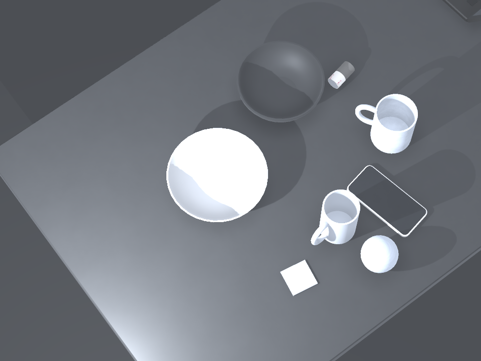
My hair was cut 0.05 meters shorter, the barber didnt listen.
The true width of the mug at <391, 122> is 0.1 meters.
